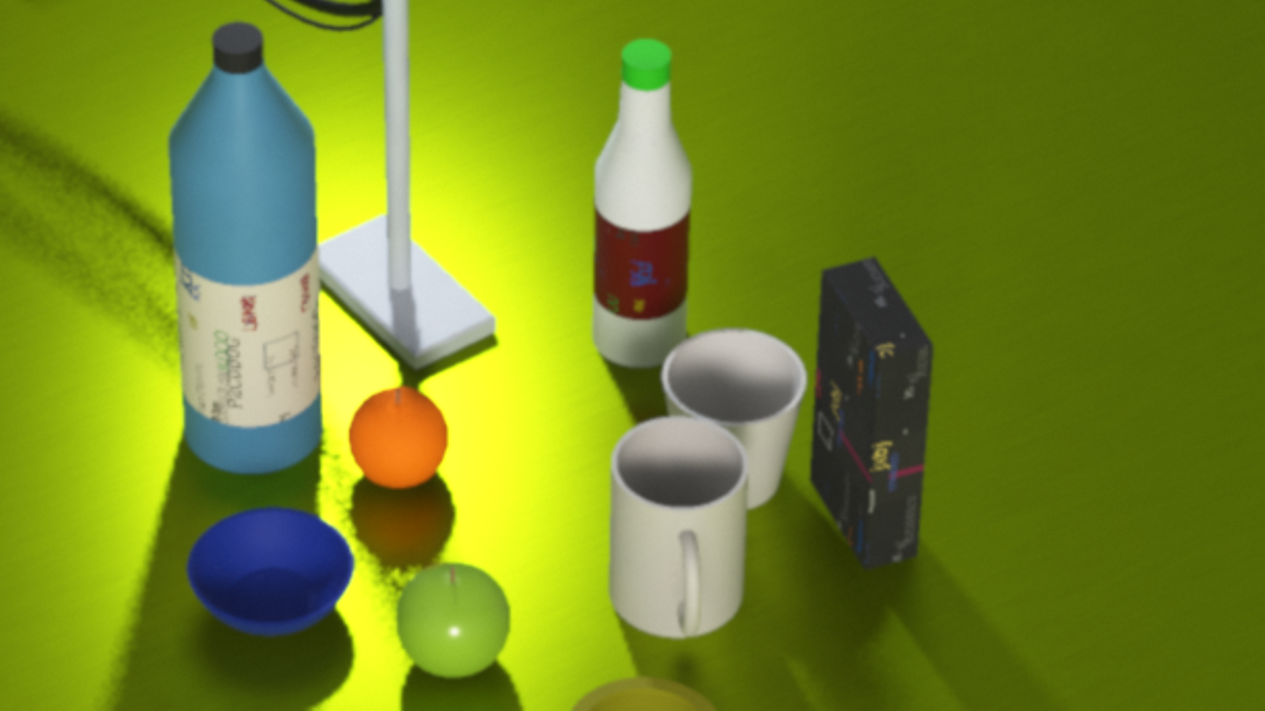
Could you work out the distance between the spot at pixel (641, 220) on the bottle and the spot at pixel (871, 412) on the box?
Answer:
approx. 0.22 m
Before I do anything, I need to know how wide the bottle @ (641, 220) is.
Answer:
approx. 0.06 m
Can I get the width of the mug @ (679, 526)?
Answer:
approx. 0.08 m
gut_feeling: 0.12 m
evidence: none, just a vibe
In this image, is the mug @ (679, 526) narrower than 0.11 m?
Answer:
yep
